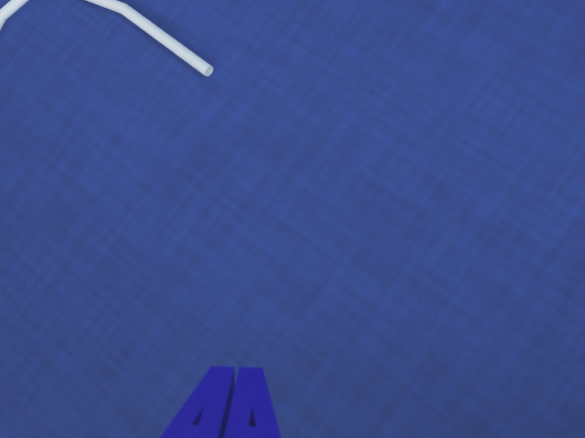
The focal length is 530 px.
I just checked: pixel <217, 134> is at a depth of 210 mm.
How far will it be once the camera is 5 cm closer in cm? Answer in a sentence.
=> Going by the figure you gave, it's 16 cm.
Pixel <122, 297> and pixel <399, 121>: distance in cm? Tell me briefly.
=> 12.5 cm
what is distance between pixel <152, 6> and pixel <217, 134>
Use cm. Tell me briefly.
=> Straight line: 6.9 cm.
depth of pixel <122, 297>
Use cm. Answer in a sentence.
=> The camera is 20.3 cm from pixel <122, 297>.
